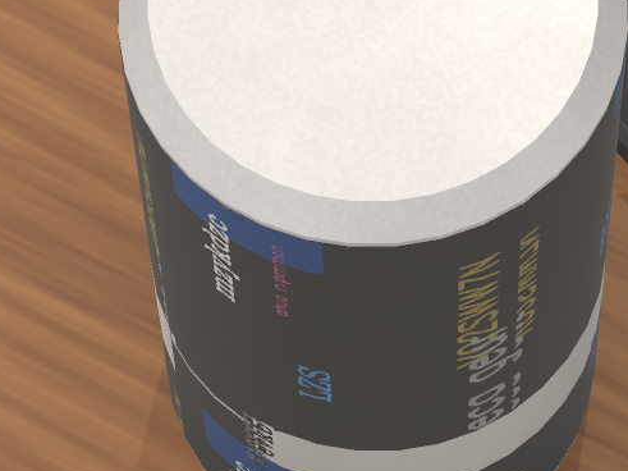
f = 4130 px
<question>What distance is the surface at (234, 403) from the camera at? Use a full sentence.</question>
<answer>Along the camera's viewing axis, the surface at (234, 403) is 23.2 inches out.</answer>
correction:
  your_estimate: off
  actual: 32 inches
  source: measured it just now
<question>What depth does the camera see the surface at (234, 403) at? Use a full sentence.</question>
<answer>The camera is separated from the surface at (234, 403) by 32 inches.</answer>
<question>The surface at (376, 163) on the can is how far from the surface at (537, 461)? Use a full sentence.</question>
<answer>The distance from the surface at (376, 163) on the can to the surface at (537, 461) is 5.8 inches.</answer>
